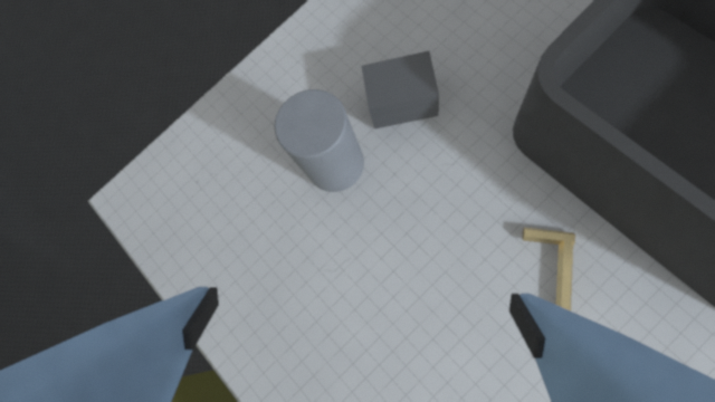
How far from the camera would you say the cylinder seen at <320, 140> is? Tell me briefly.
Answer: Roughly 210 mm from the viewpoint.
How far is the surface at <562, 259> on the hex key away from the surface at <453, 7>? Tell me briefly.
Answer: Approximately 165 mm.
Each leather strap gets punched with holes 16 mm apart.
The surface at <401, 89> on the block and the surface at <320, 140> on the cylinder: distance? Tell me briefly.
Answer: roughly 63 mm
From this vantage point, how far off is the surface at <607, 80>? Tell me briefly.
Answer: I'd say 255 mm.
